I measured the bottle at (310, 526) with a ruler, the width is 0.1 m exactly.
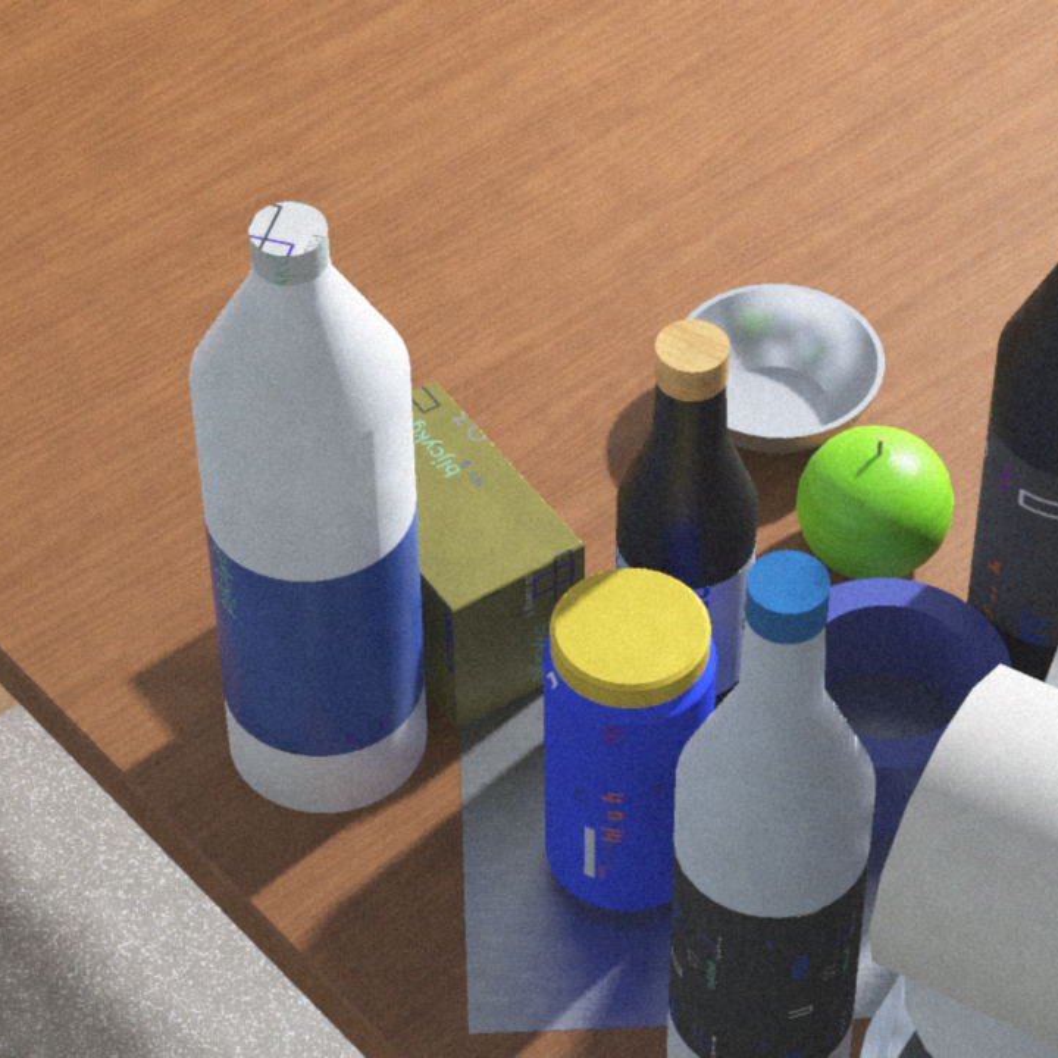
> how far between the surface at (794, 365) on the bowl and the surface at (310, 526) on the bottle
0.45 m
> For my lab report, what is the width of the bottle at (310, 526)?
0.1 m
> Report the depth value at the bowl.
2.11 m
